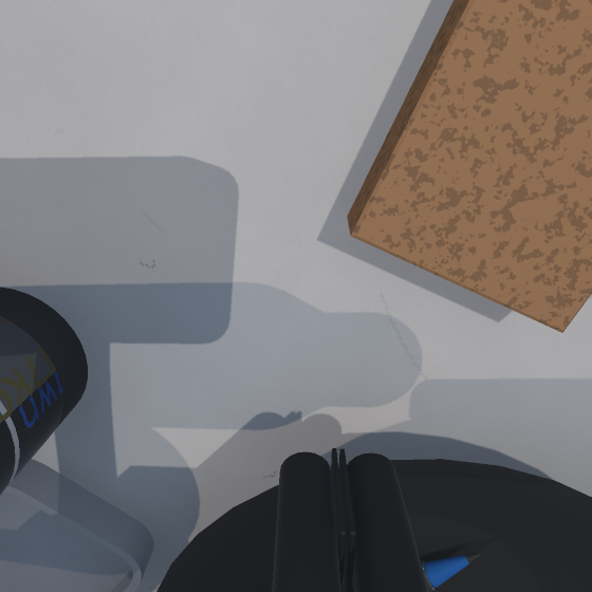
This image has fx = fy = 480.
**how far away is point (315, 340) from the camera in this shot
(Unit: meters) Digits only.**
0.141

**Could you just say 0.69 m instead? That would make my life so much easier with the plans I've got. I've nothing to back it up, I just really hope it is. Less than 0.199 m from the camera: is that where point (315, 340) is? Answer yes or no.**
yes

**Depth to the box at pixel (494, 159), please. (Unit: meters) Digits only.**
0.099

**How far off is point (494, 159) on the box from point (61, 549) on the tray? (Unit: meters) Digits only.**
0.189

